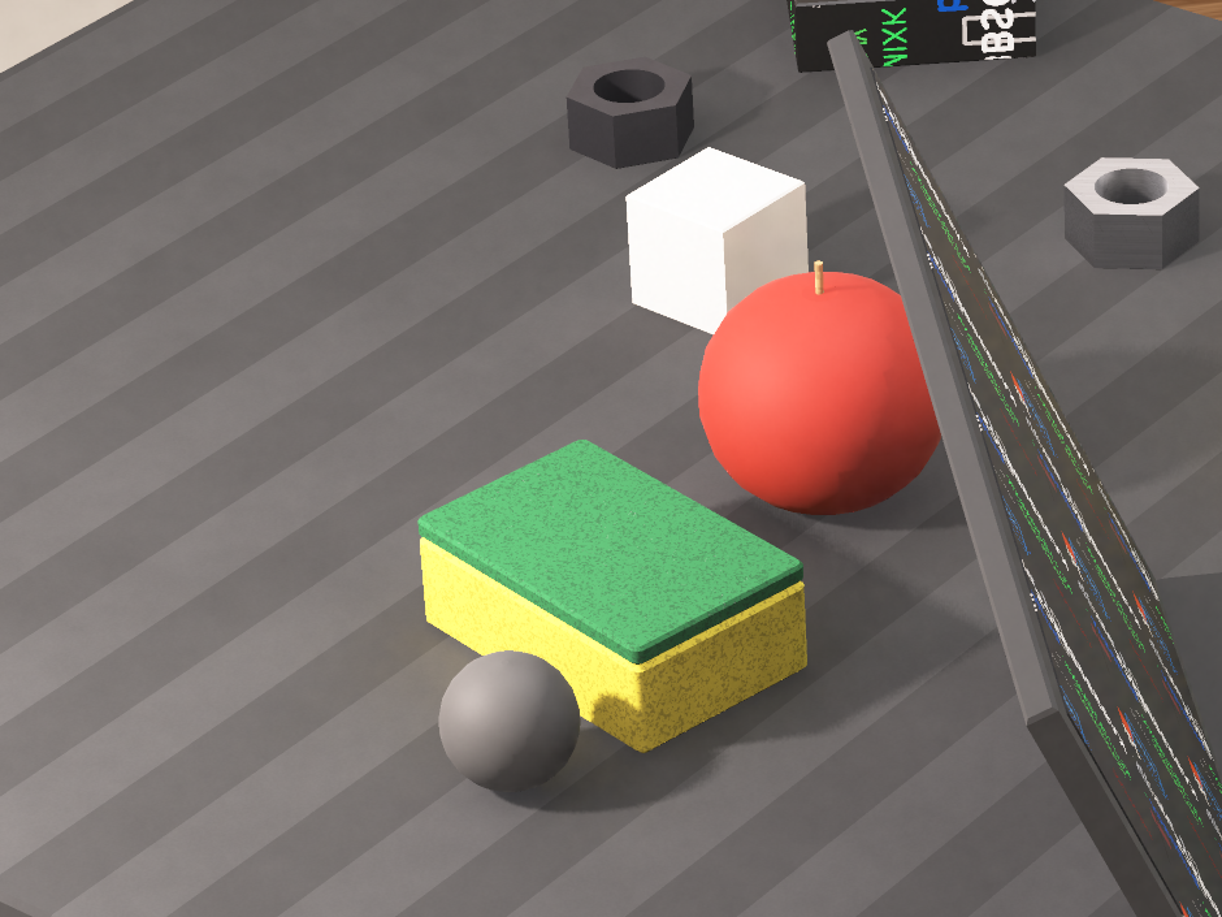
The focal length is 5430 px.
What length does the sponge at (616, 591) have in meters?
0.11 m
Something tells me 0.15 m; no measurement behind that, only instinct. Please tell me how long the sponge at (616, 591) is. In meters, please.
0.11 m
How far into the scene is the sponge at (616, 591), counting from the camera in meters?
1.55 m
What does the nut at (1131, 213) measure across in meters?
0.04 m
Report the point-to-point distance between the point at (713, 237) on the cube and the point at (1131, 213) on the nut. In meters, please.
0.14 m
